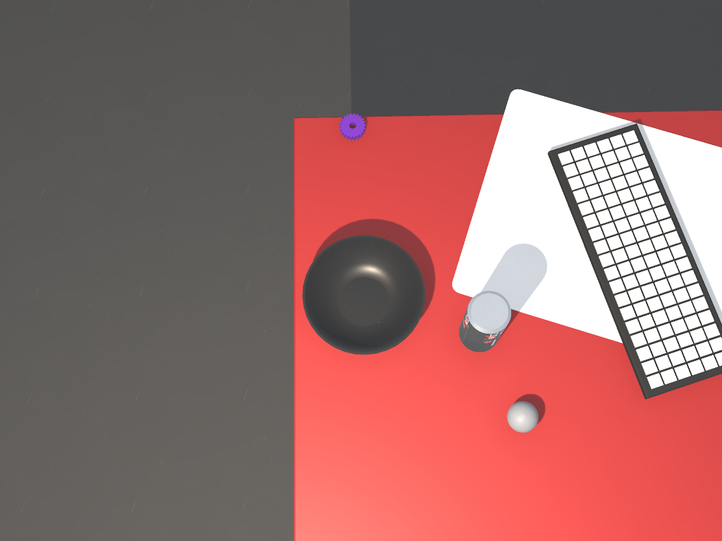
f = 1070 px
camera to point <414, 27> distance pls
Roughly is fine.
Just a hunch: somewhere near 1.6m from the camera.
2.2m.
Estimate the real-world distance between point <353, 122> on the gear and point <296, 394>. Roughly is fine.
0.4m.
